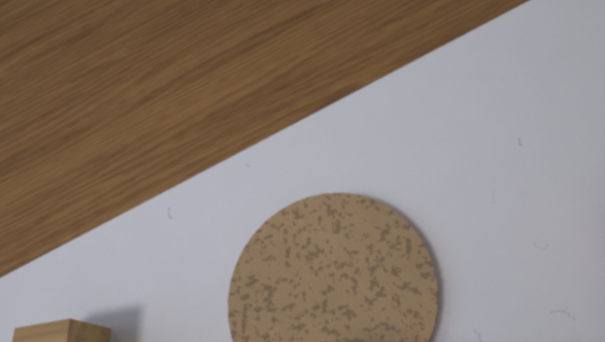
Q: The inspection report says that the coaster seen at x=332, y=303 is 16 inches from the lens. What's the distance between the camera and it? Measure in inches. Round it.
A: 16 inches
